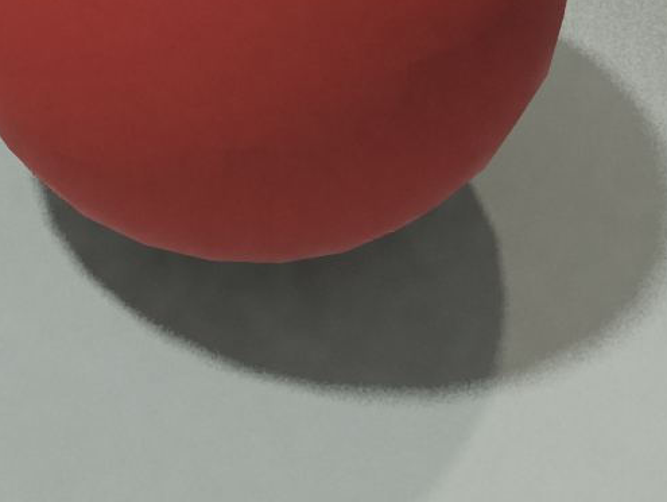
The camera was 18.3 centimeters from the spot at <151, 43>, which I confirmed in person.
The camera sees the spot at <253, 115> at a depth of 18.6 centimeters.
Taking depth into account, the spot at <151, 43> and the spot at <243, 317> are 4.3 centimeters apart.
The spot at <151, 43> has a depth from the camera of 18.3 centimeters.
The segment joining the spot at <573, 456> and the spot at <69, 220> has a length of 5.8 centimeters.
